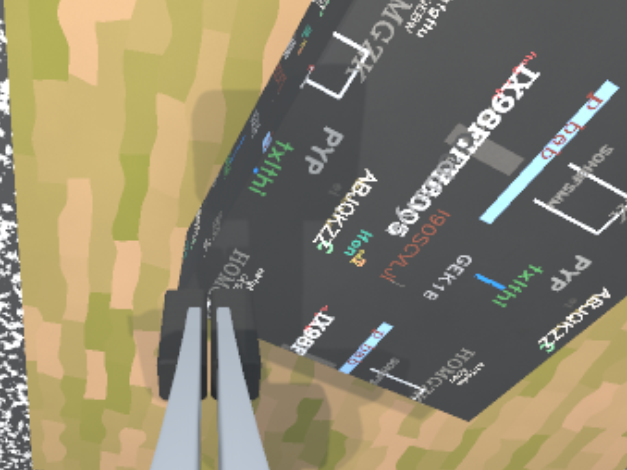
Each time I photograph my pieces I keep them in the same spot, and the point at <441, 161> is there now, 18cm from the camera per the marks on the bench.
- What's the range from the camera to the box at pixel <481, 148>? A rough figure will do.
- 18cm
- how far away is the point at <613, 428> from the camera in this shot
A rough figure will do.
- 39cm
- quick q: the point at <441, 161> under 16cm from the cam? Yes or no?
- no
